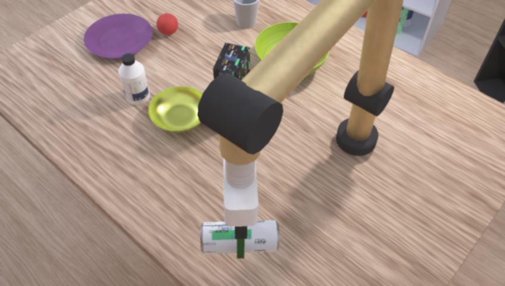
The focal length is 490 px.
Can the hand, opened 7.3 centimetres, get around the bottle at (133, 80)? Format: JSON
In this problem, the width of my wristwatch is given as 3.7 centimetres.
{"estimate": true}
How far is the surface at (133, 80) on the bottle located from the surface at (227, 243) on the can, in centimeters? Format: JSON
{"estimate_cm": 54}
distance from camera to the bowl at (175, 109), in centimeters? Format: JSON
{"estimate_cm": 124.2}
